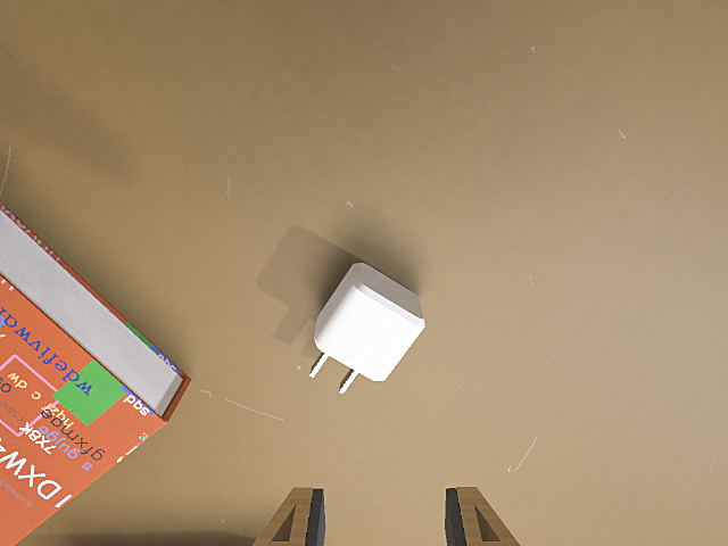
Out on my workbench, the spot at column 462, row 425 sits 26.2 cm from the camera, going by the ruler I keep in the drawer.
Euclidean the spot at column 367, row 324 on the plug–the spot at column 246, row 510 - 12.8 cm.
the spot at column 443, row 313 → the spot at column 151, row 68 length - 14.6 cm.
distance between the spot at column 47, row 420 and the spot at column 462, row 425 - 17 cm.
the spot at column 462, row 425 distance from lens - 26.2 cm.
